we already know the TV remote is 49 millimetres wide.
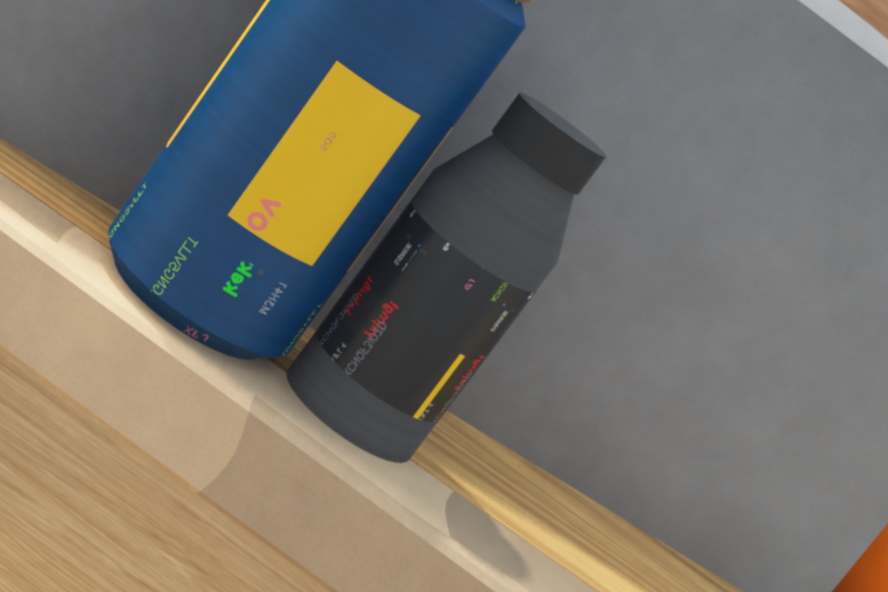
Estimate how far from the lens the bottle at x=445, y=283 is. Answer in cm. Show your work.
Real span ≈ 4.3 cm
Edges: (389, 230), (512, 322)
Apparent span = √((512 - 389)² + (322 - 230)²) = 154 px
Focal length ≈ 1840 px
Distance = focal length × real span / apparent span = 1840 × 4.3 / 154 = 51.4 cm
